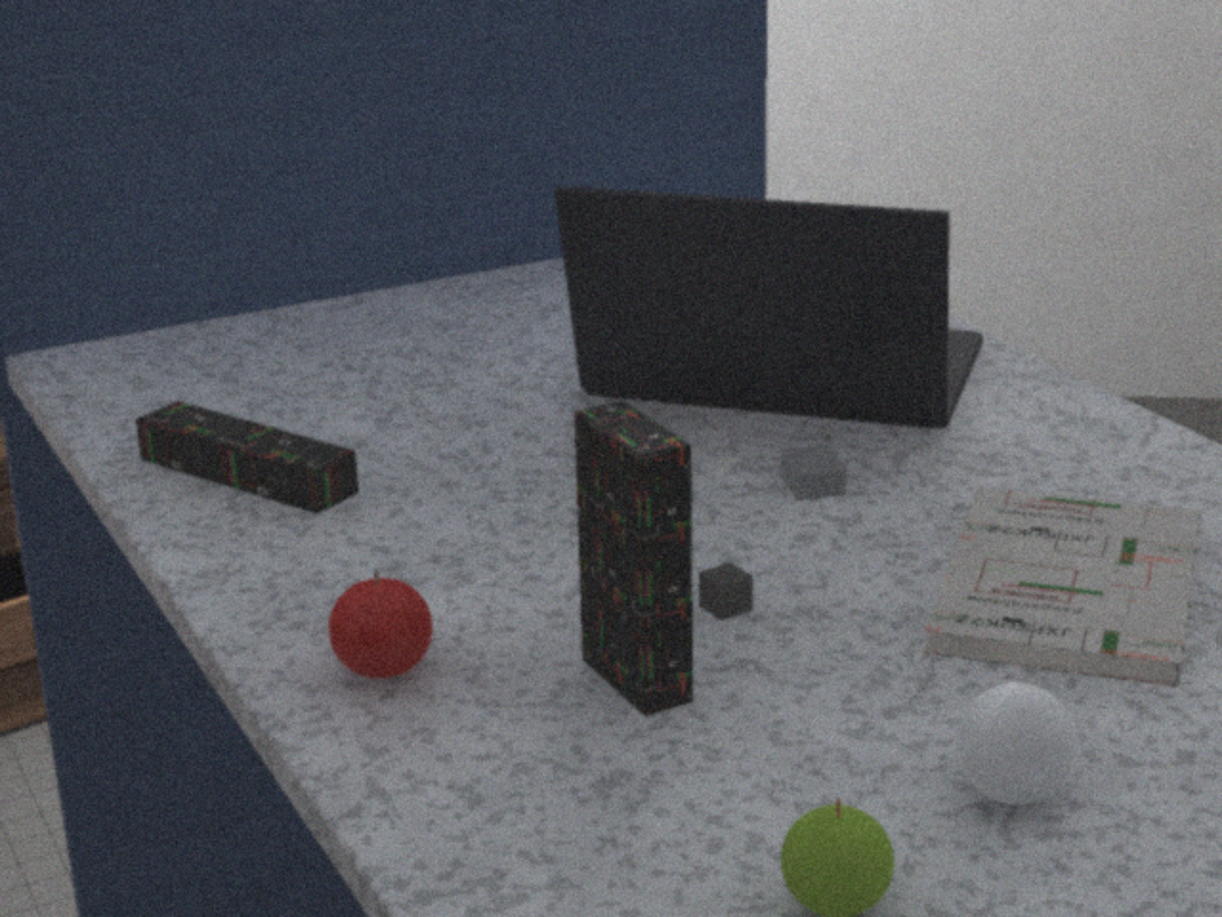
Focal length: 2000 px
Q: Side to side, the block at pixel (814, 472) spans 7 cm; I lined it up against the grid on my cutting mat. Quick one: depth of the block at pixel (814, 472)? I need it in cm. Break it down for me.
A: Real span = 7.0 cm (your figure)
Opposite edges: (781, 475), (846, 468)
Span in the image = √((846 − 781)² + (475 − 468)²) = 65 px
Depth = focal length × real span / span in the image = 2000 × 7.0 / 65 = 215.4 cm
